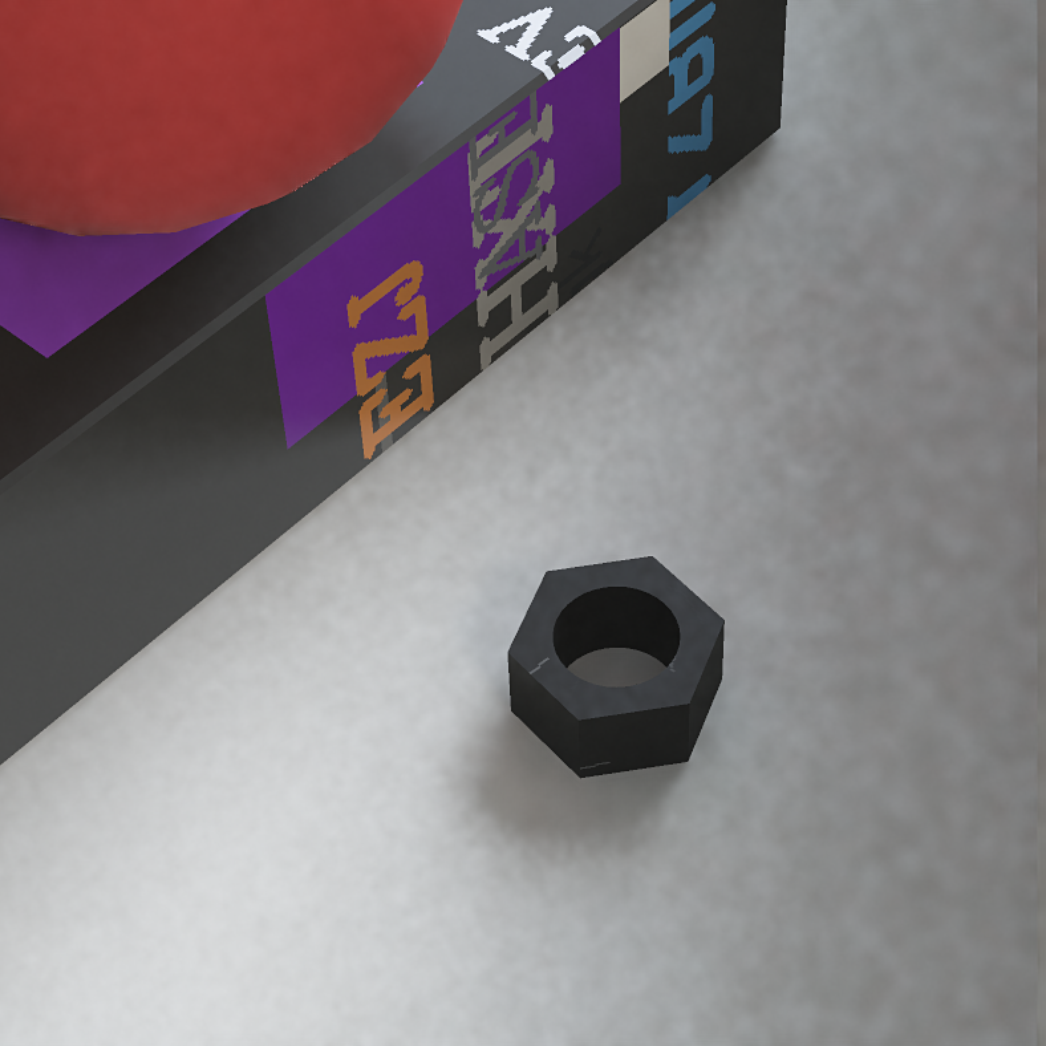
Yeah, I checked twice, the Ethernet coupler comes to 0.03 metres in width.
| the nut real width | 0.022 metres. |
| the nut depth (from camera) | 0.283 metres. |
